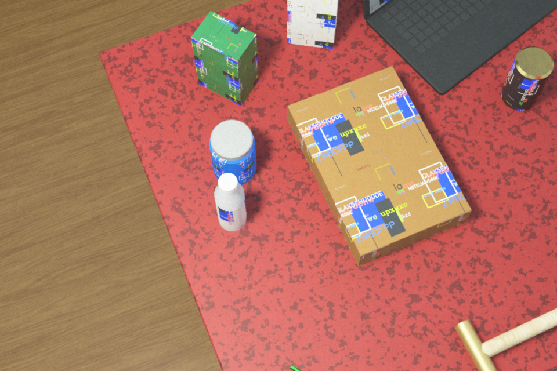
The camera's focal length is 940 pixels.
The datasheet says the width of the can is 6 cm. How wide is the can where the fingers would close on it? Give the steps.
Physical span = 6.0 cm, as given
No estimate is needed, so the answer is 6.0 cm.
